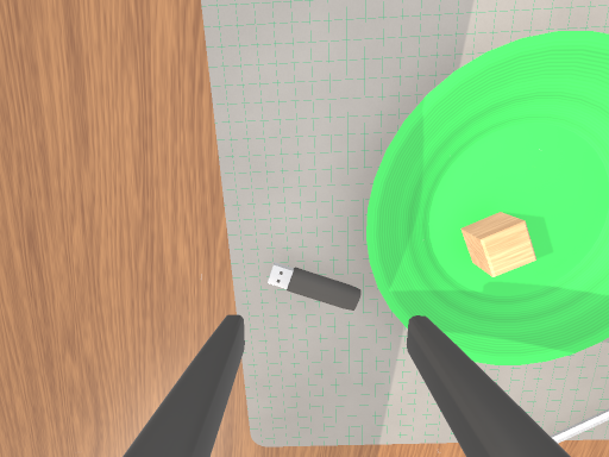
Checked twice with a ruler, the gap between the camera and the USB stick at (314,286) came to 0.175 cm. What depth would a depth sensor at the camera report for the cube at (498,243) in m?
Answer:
0.149 metres or so.
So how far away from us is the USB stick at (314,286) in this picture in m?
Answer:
About 0.175 metres, going by the photo. Is 0.175 cm a typo?
